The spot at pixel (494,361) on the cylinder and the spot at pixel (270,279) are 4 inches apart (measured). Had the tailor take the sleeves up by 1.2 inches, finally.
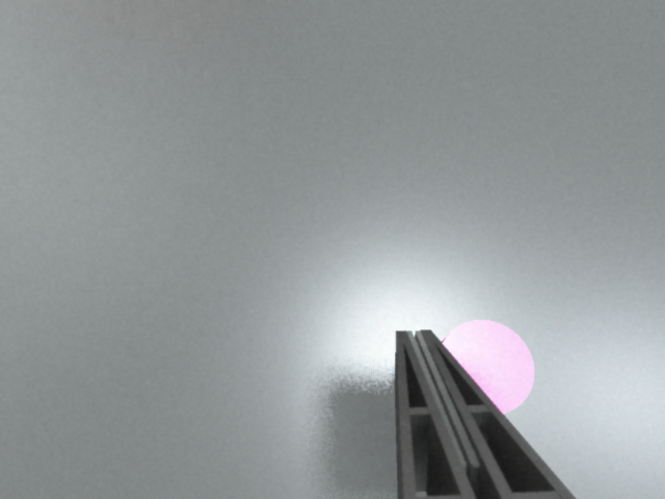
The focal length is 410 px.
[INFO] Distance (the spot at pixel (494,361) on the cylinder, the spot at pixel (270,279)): 4 inches
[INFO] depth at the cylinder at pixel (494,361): 5 inches
